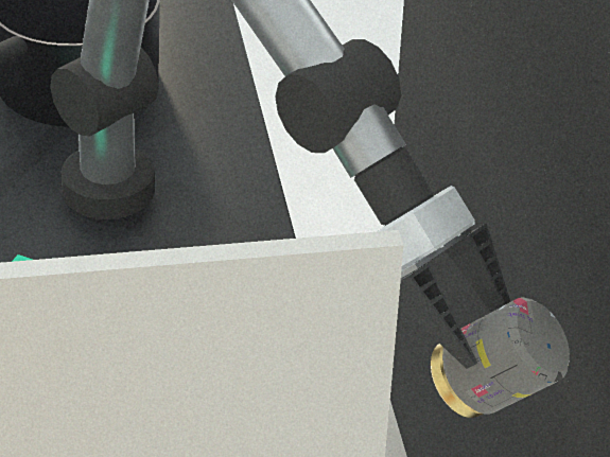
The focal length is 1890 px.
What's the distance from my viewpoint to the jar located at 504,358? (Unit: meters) The jar located at 504,358 is at a depth of 1.68 m.
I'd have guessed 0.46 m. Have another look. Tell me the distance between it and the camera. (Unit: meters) Seen from the camera, the jar located at 504,358 lies at a depth of 1.68 m.
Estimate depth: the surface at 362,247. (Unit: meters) Seen from the camera, the surface at 362,247 lies at a depth of 1.54 m.
